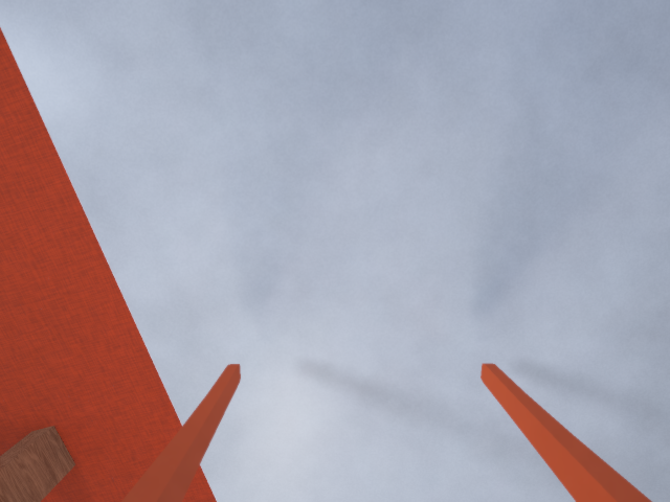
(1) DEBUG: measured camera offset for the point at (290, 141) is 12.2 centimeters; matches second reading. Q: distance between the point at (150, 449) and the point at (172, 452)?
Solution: 155.8 centimeters.
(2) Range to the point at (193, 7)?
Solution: 11.2 centimeters.
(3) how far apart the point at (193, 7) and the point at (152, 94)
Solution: 3.7 centimeters.
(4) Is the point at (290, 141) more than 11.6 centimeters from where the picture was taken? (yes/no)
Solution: Yes.
